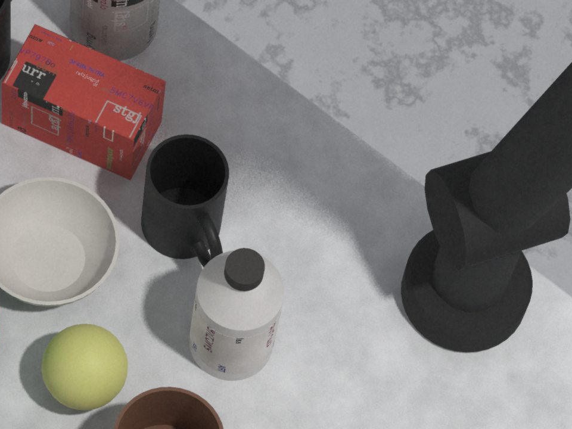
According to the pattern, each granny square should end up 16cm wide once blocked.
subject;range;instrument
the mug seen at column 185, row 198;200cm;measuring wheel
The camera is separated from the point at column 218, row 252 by 192cm.
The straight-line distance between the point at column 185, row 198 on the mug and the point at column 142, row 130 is 7cm.
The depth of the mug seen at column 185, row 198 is 200cm.
